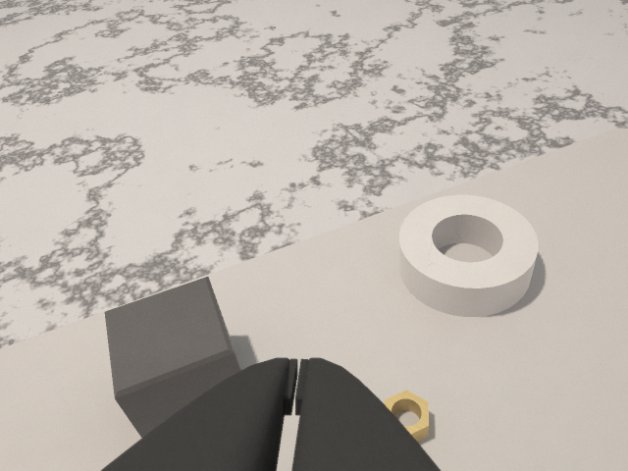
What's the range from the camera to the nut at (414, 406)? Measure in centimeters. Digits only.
19.7
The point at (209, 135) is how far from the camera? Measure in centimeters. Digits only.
37
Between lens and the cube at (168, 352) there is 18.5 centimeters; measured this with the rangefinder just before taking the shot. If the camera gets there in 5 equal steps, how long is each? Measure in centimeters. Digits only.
3.7
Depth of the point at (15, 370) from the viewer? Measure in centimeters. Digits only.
23.7
